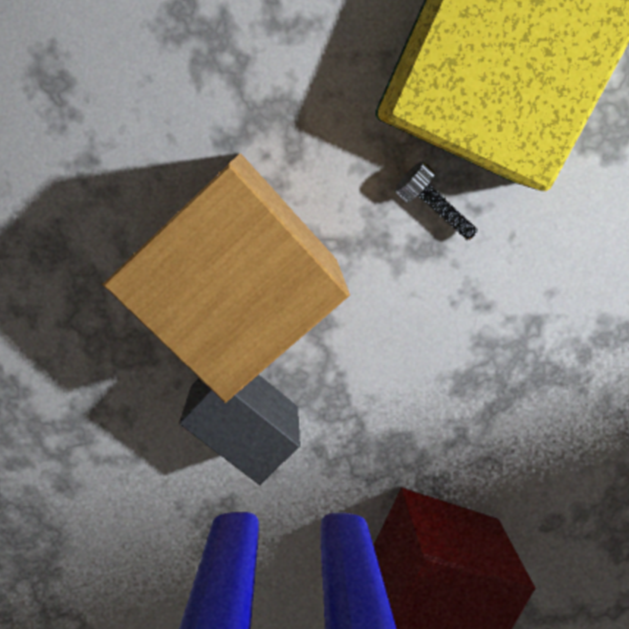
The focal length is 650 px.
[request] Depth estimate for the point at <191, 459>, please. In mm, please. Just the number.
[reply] 266
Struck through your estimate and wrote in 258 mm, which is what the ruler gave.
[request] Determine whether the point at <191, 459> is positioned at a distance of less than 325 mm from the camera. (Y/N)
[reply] Y
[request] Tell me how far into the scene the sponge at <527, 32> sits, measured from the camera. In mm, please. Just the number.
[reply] 193
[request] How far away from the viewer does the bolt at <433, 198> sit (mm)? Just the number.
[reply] 223
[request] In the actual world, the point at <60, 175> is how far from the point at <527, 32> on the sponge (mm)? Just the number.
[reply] 156
